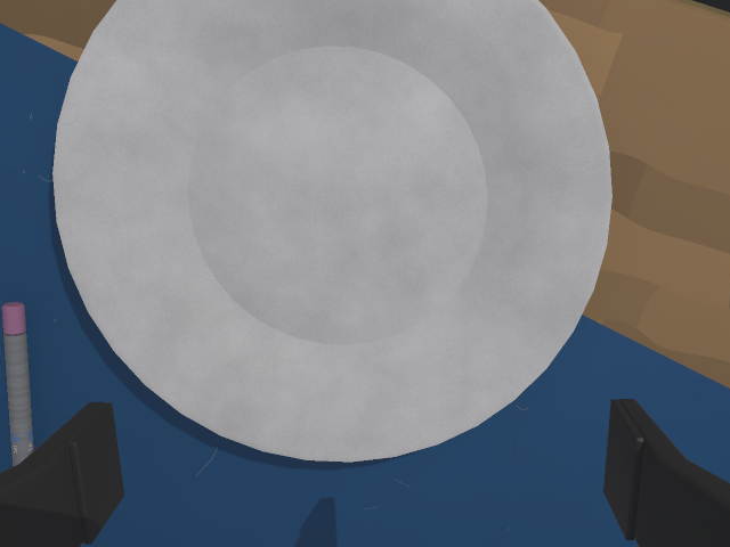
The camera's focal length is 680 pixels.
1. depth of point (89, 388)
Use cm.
35 centimetres from the camera.
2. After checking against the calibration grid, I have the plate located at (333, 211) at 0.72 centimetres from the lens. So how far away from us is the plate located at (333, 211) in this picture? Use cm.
I think there's been a mix-up: it looks like 31.6 centimetres, not 0.72 centimetres.
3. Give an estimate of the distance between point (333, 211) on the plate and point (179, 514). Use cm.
18.1 centimetres or so.
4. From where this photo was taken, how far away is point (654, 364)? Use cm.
The depth is 32.6 centimetres.
